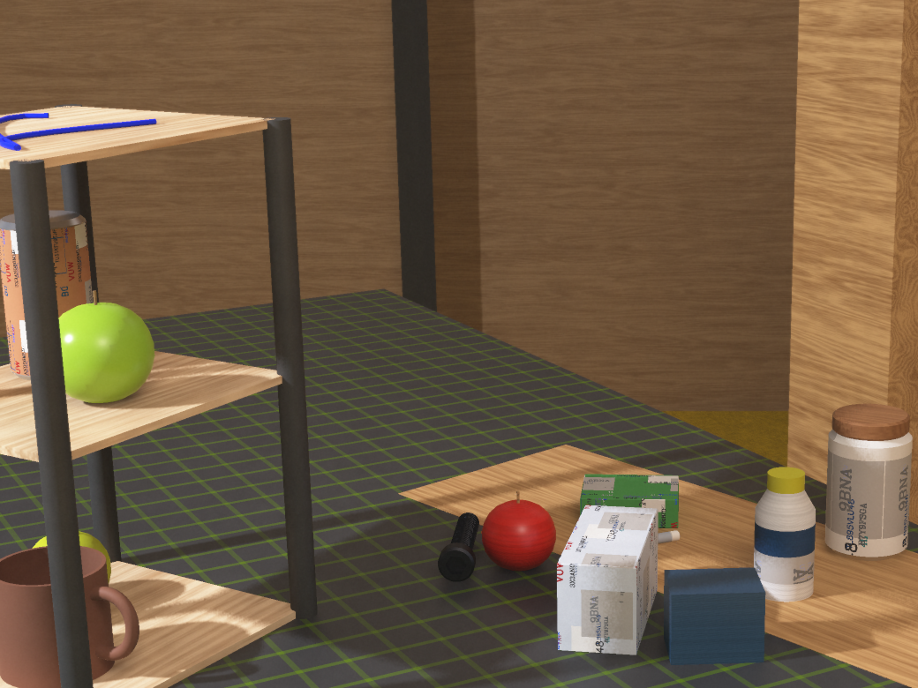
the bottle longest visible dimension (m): 0.11
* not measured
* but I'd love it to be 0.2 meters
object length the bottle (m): 0.11
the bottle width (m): 0.05
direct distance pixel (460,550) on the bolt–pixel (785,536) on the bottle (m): 0.27
